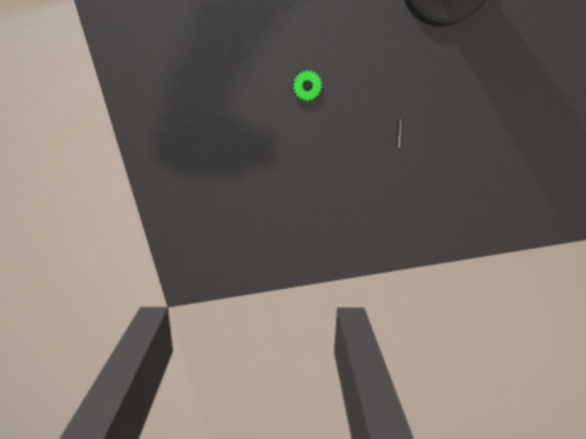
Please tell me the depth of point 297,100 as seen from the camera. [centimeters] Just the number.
41.5
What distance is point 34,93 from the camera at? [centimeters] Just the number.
118.6
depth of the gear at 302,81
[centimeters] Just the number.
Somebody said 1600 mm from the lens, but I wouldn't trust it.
39.9
